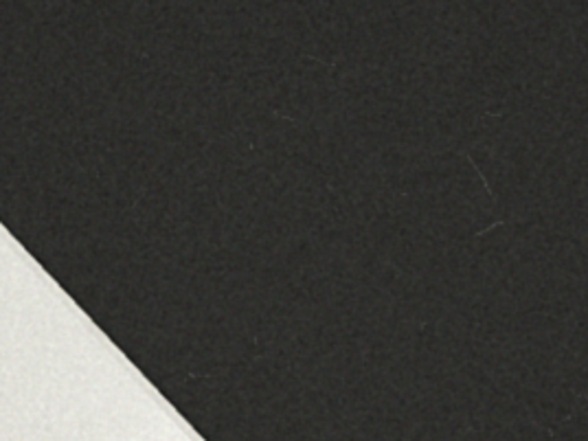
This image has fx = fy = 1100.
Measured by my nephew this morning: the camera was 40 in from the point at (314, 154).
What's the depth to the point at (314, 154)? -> 40 in
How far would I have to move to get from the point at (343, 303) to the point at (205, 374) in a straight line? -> about 5.3 in
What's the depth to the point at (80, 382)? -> about 8.5 in
